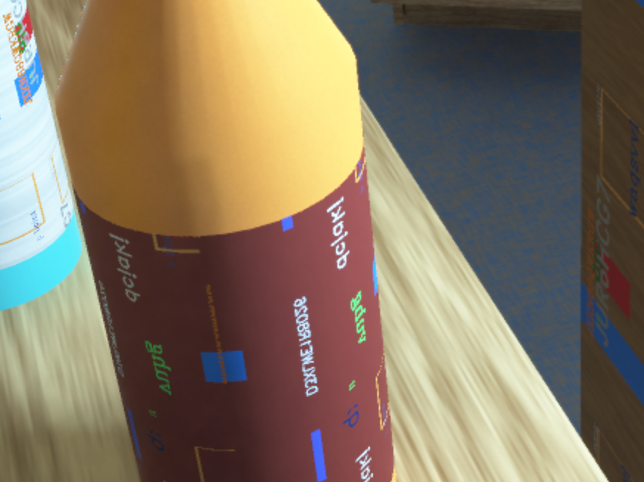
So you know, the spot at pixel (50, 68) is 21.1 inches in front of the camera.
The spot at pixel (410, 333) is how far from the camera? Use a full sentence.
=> The scene depth at the spot at pixel (410, 333) is 15.5 inches.
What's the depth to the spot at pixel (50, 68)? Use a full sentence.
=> Along the camera's viewing axis, the spot at pixel (50, 68) is 21.1 inches out.
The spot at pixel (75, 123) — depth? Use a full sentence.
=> The scene depth at the spot at pixel (75, 123) is 10.5 inches.
